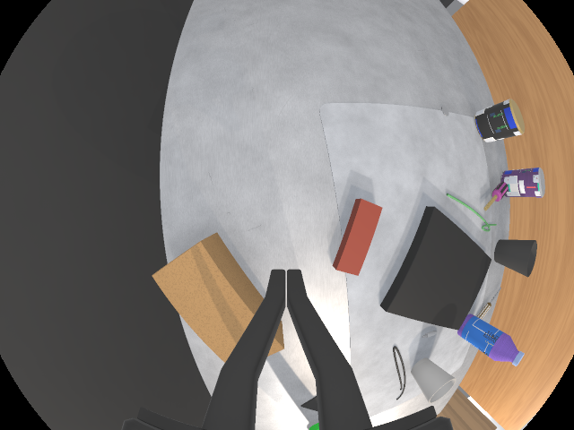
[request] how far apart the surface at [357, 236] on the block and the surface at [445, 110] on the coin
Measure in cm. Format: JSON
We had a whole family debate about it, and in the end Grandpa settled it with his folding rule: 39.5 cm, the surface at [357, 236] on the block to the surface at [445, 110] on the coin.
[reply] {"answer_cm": 39.5}
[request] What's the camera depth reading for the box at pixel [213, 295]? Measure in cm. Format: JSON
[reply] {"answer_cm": 23.6}
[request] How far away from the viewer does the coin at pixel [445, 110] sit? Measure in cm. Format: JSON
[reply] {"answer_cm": 32.5}
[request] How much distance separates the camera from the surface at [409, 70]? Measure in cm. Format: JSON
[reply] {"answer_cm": 31.7}
